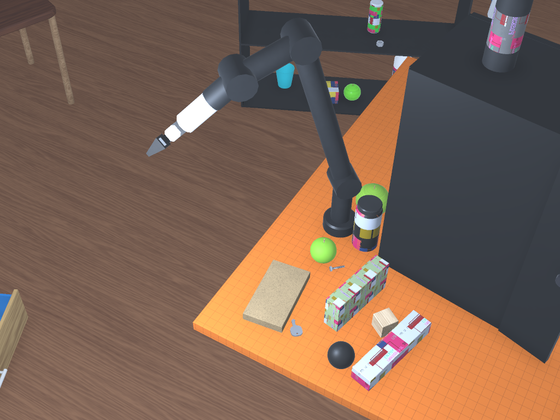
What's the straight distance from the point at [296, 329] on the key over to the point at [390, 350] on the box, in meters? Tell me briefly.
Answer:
About 0.21 m.
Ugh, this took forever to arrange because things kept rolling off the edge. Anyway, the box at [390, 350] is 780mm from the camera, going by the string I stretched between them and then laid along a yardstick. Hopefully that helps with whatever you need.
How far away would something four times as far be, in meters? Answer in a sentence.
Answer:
That comes to 3.12 m.
